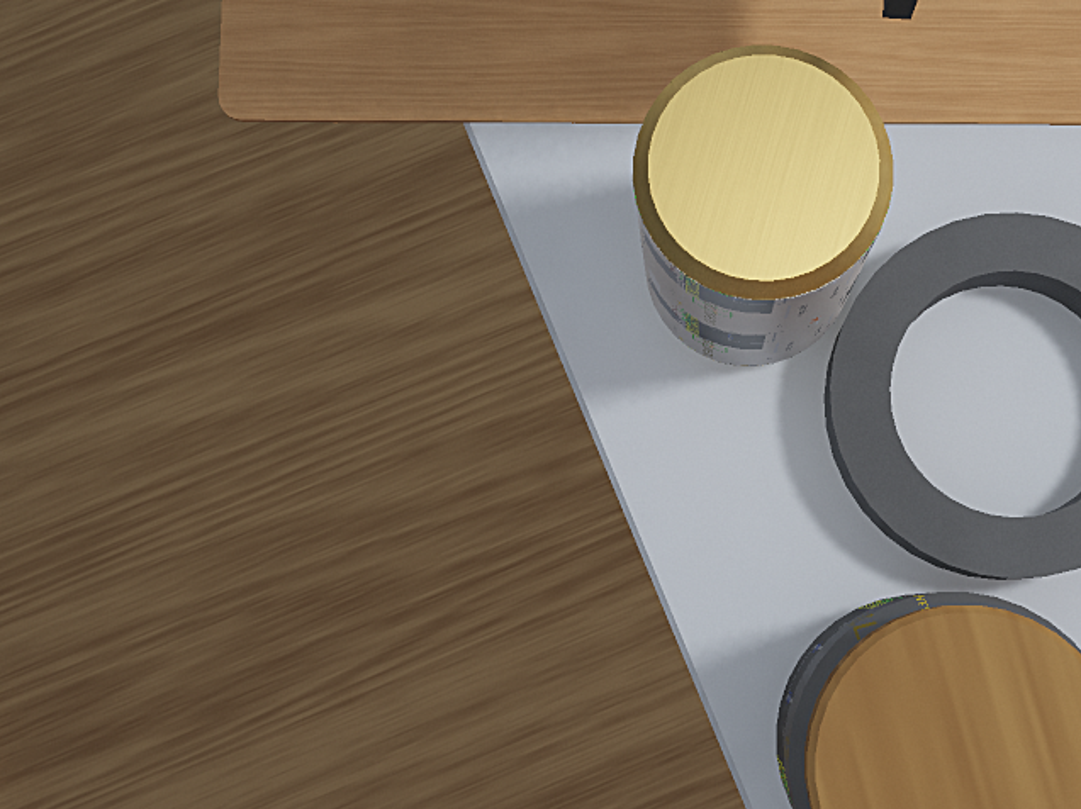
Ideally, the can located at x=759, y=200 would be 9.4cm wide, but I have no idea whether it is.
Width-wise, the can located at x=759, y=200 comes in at 6.3cm.
